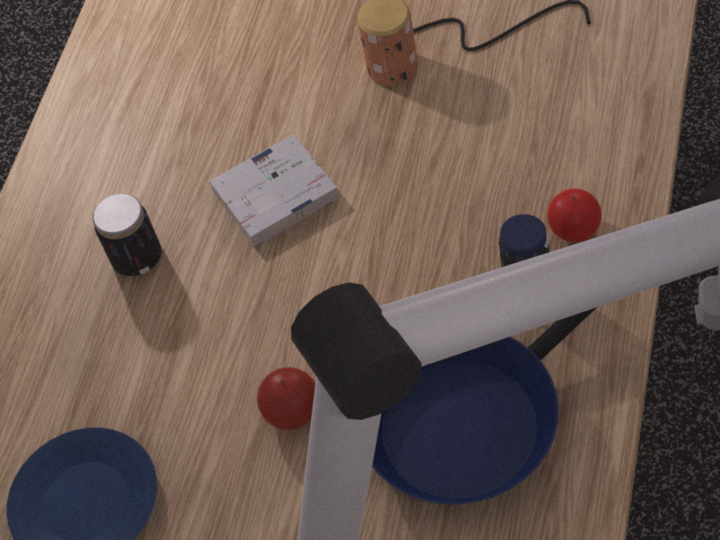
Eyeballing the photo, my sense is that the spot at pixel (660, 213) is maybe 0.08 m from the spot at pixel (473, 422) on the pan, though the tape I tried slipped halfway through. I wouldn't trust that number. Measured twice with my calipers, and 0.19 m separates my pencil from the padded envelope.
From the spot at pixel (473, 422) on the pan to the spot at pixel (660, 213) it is 0.39 m.
